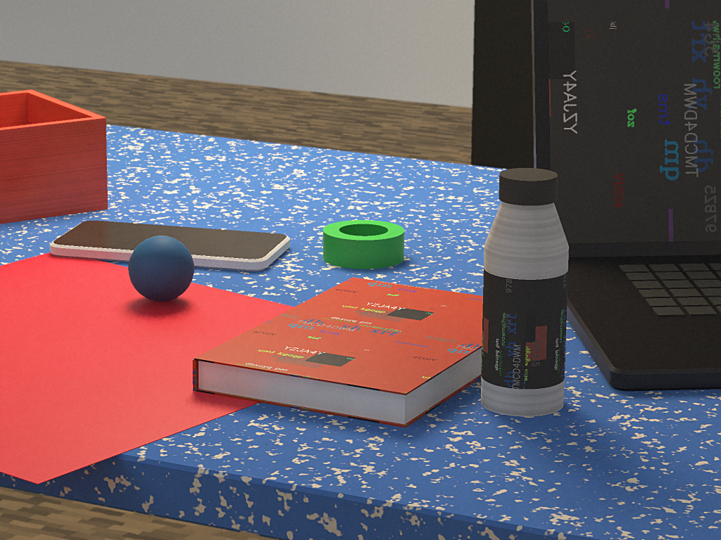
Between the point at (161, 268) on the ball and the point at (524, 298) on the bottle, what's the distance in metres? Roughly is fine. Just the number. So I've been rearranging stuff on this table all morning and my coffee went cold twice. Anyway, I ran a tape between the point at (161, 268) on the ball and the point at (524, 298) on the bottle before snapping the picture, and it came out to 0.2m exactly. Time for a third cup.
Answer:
0.2
